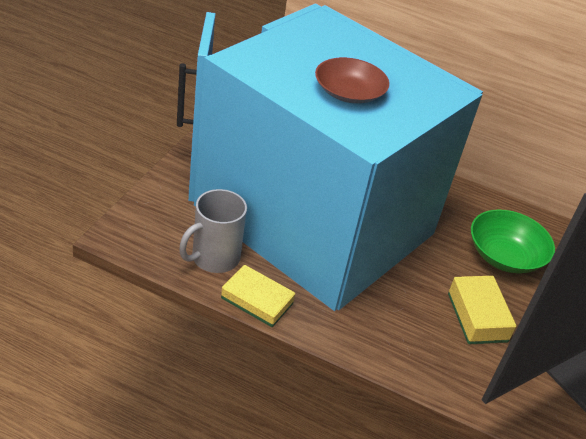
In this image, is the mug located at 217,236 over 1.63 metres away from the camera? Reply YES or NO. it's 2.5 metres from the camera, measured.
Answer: YES
